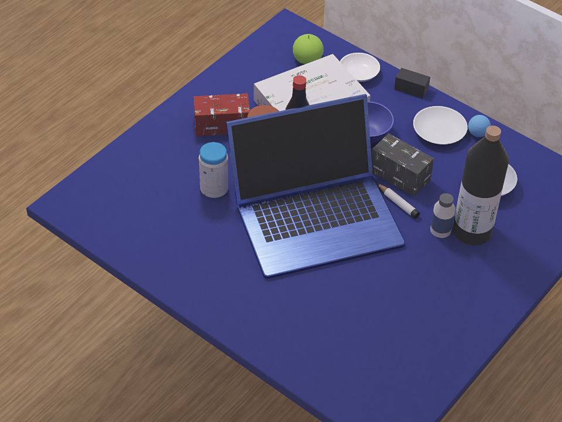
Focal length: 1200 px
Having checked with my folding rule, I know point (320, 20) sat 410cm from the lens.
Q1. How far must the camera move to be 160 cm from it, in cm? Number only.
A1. 250

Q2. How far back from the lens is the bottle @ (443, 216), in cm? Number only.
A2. 260

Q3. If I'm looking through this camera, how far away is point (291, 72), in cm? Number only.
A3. 292

